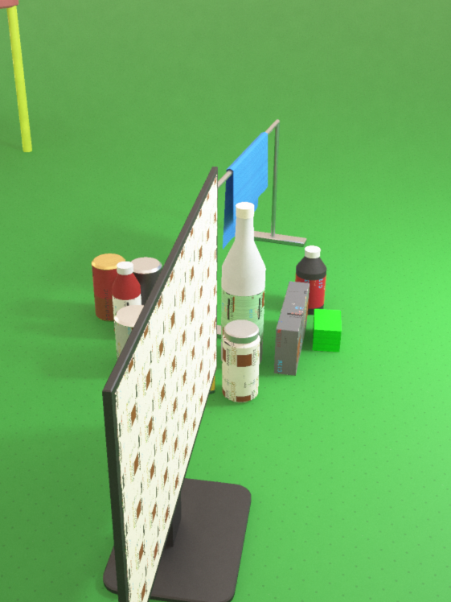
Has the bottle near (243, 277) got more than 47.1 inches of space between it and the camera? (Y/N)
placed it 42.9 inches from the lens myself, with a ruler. N
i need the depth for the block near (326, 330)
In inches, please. 46.7
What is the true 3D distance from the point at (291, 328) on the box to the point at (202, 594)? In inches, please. 16.7
